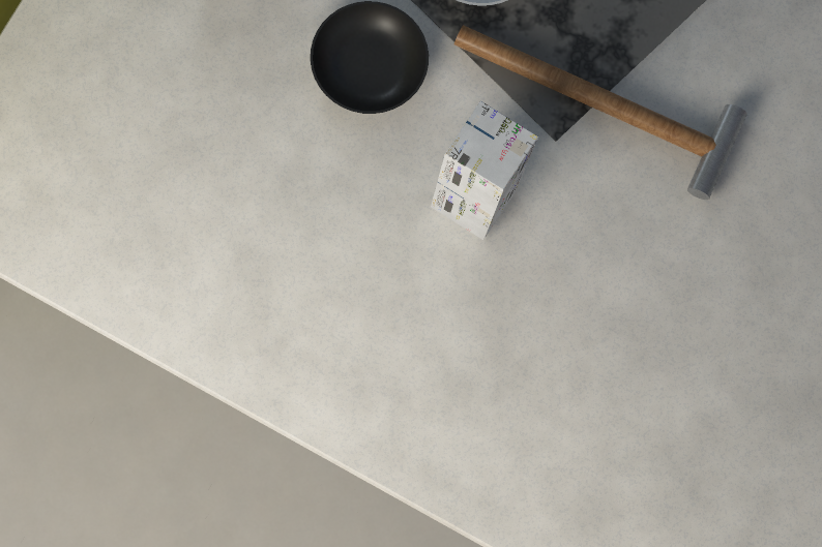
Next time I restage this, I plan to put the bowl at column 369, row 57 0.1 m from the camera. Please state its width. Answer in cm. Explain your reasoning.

Distance from the camera ≈ 227.1 cm
Opposite edges: (311, 57), (428, 57)
Size in pixels = 428 - 311 = 117 px
Focal length ≈ 1980 px
Physical size = distance from the camera * size in pixels / focal length = 227.1 * 117 / 1980 = 13.4 cm
